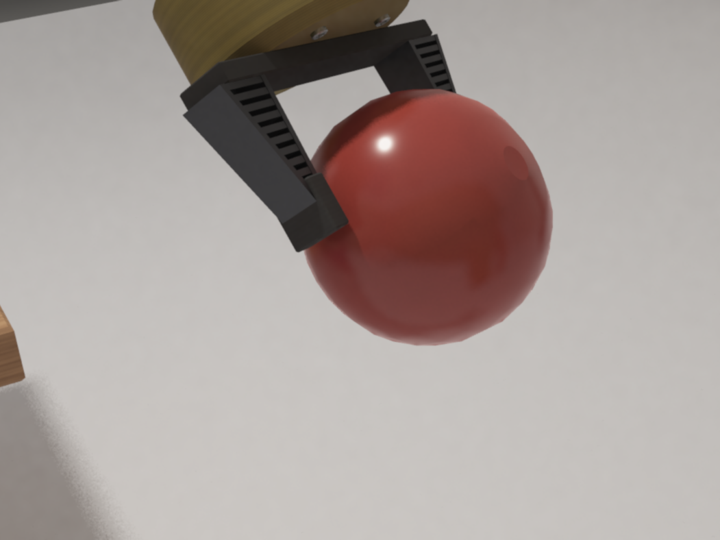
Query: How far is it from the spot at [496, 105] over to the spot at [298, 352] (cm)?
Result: Looks like 137.9 cm.
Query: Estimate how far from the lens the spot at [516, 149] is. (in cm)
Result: It's about 32.7 cm away.
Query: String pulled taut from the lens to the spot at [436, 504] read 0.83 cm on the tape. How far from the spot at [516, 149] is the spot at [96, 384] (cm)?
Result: I'd say 155 cm.
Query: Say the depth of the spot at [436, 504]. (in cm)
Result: I think there's been a mix-up: it looks like 141.2 cm, not 0.83 cm.
